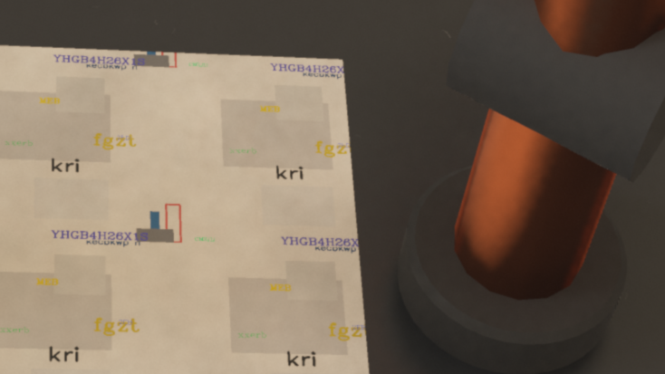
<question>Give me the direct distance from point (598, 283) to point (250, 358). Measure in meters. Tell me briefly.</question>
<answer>Just about 0.176m.</answer>
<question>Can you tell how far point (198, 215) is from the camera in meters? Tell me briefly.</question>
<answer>Close to 1.191m.</answer>
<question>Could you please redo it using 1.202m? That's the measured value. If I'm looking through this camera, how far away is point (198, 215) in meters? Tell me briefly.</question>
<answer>Using the given value, 1.202m.</answer>
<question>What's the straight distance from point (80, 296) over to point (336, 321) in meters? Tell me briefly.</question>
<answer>Straight line: 0.129m.</answer>
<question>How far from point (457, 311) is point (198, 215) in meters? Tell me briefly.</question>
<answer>0.15m</answer>
